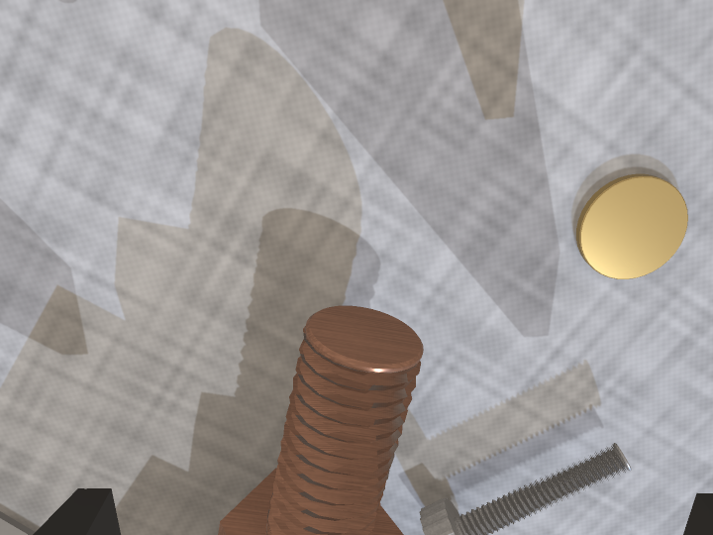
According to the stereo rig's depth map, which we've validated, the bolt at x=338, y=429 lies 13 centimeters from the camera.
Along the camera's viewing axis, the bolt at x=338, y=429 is 13 centimeters out.
